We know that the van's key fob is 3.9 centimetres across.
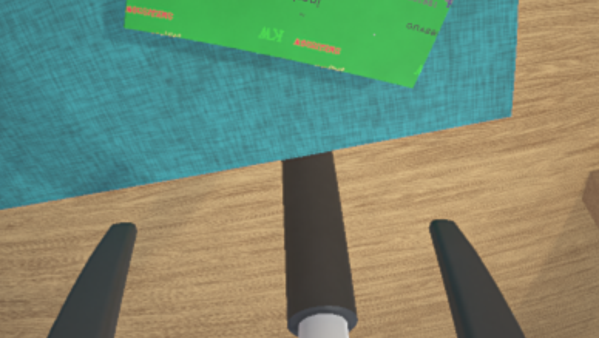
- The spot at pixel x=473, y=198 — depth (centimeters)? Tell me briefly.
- The depth of the spot at pixel x=473, y=198 is 146.5 centimetres.
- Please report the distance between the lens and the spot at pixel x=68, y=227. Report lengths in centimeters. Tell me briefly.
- The camera sees the spot at pixel x=68, y=227 at a depth of 146.8 centimetres.
